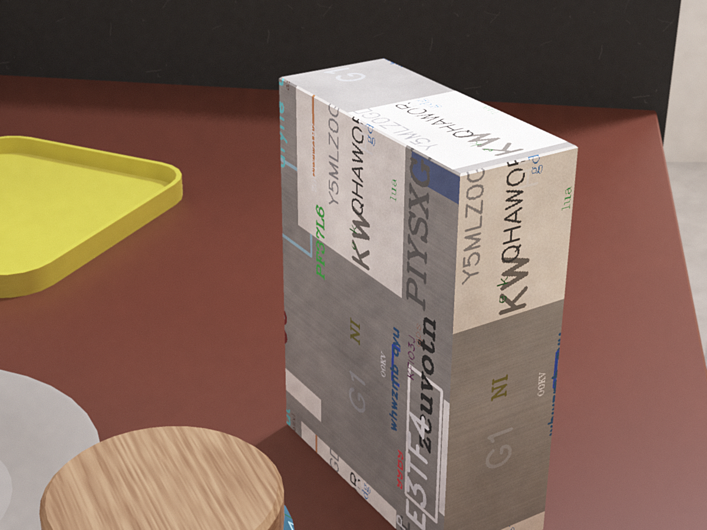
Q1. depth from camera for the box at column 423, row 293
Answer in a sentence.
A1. It's 524 mm away.

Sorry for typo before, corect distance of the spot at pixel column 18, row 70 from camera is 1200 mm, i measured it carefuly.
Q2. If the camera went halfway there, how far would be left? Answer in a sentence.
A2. That would be 600 mm.

